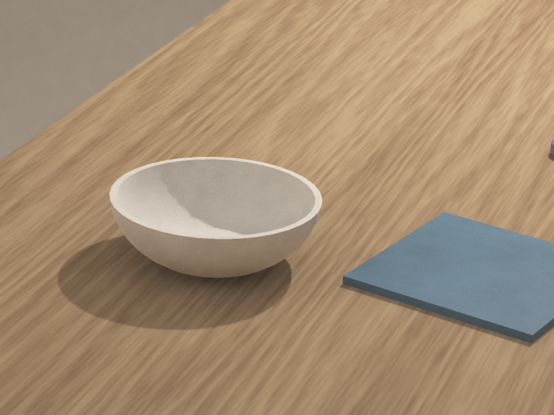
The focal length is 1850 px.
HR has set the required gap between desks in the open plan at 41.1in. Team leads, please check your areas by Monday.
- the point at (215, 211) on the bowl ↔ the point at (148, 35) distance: 110.6in
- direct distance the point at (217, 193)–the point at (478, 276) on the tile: 5in
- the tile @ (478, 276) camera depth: 31in
